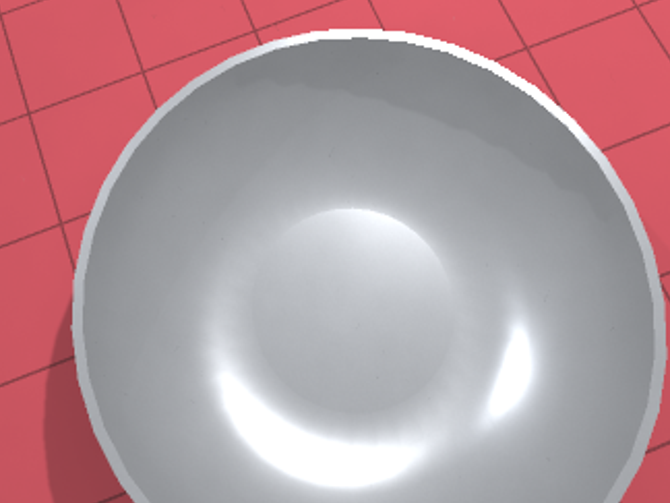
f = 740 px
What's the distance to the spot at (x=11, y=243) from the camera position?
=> 24.8 centimetres
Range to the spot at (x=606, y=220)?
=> 22.6 centimetres
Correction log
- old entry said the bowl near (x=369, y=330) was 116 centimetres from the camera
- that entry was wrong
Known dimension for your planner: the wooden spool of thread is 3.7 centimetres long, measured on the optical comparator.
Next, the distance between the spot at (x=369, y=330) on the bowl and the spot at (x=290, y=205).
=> 4.8 centimetres
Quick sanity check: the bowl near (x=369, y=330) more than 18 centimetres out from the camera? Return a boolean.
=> true
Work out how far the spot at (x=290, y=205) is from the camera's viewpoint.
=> 25.1 centimetres
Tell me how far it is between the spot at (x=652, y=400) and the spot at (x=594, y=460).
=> 2.2 centimetres
